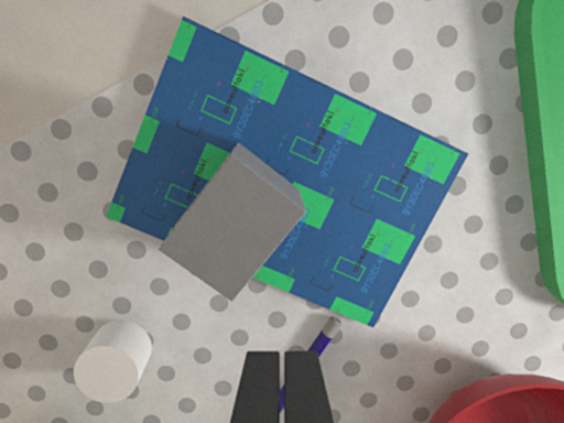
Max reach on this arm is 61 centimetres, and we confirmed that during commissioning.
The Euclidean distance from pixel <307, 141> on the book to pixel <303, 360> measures 23.4 centimetres.
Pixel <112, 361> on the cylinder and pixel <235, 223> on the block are 14.8 centimetres apart.
